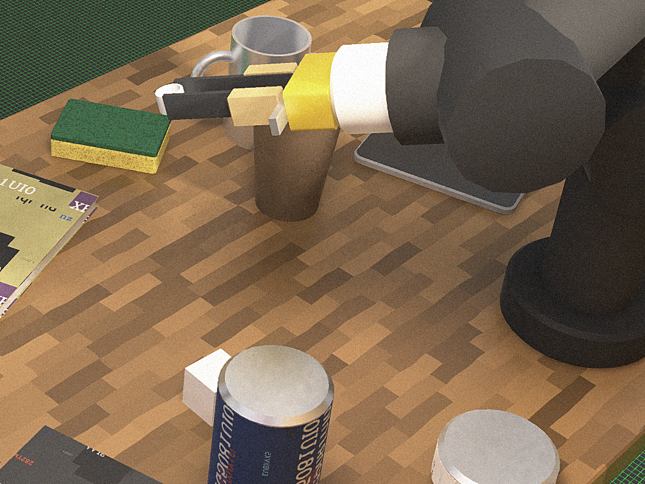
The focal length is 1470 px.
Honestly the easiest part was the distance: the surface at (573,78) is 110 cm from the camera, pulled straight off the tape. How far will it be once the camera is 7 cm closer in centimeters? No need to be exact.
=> 103 cm
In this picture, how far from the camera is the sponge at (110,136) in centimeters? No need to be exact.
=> 159 cm
